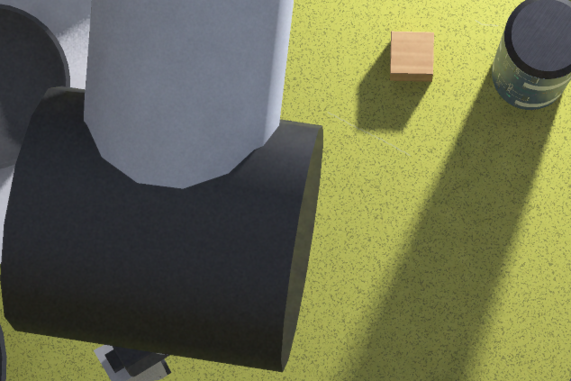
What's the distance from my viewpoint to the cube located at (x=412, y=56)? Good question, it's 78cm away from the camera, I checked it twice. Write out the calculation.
Depth = 78.0 cm (given)
So the depth is 78.0 cm.
